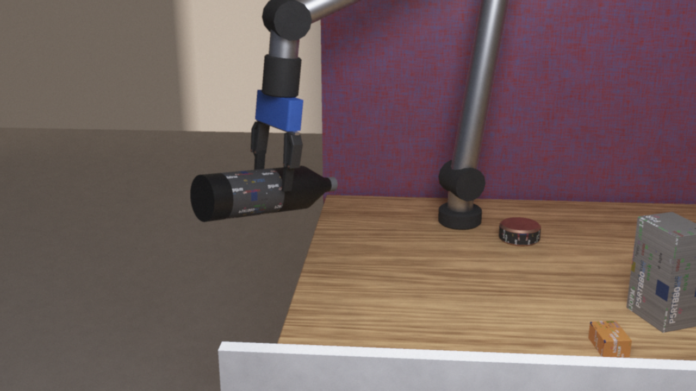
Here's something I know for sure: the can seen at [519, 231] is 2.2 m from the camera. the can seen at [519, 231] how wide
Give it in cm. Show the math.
Distance = 220.0 cm, as given
Endpoints: (498, 231), (540, 231)
Size in pixels = 540 - 498 = 42 px
Focal length ≈ 800 px
Physical size = distance * size in pixels / focal length = 220.0 * 42 / 800 = 11.6 cm
